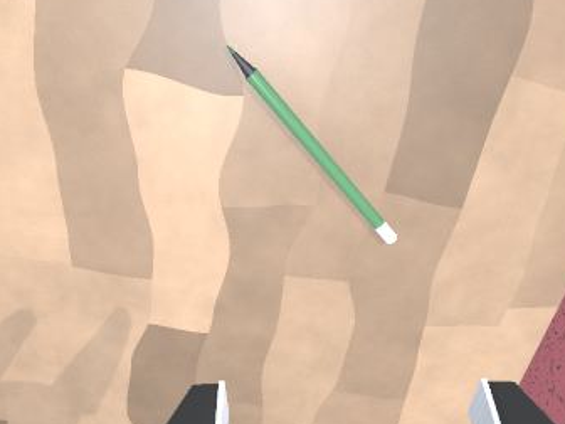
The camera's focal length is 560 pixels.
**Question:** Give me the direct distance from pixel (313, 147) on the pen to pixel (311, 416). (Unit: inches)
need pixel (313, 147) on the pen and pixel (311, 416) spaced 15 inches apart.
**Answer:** About 8 inches.

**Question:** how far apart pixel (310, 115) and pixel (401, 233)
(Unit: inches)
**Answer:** About 4 inches.

